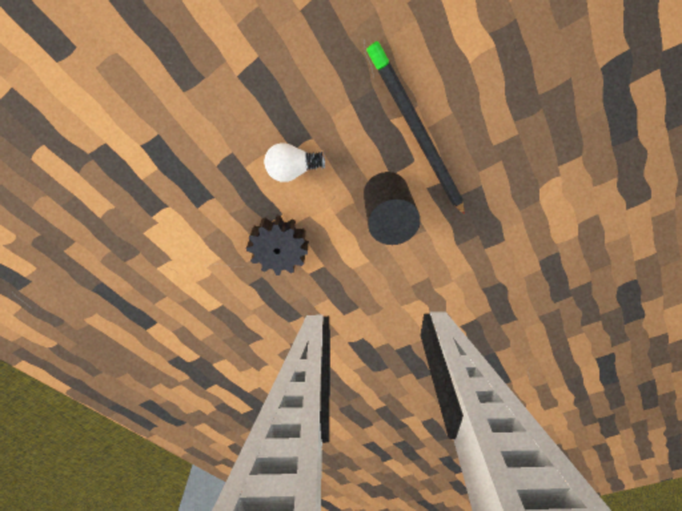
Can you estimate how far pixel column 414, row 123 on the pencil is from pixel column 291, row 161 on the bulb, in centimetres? about 8.2 centimetres
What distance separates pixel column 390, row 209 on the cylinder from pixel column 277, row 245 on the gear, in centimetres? about 9.5 centimetres
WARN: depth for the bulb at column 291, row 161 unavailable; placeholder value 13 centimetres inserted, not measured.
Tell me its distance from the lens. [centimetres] about 22.2 centimetres
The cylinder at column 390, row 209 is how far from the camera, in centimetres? about 21.7 centimetres
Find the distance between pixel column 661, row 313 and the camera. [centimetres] about 33.3 centimetres
